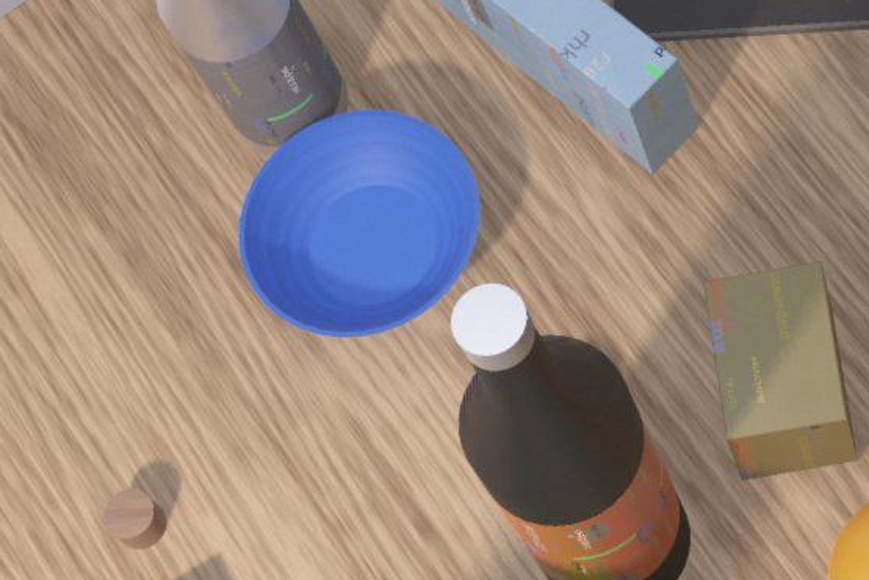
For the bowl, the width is 0.4 feet.
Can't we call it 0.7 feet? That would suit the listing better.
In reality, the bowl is 0.4 feet wide.
